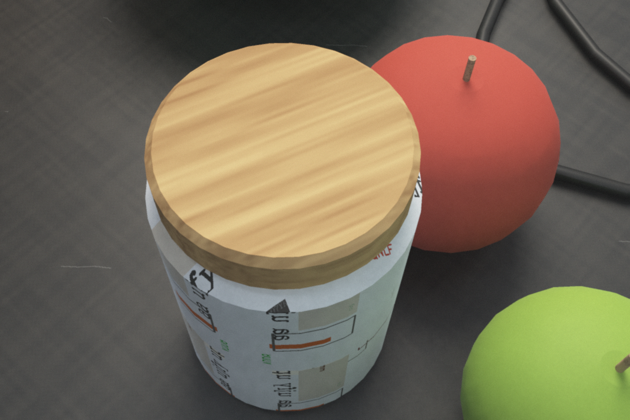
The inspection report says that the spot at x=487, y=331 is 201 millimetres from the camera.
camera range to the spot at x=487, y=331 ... 201 millimetres
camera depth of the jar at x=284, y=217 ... 146 millimetres
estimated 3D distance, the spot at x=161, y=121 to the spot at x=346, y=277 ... 52 millimetres
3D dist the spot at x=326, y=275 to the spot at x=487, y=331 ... 72 millimetres
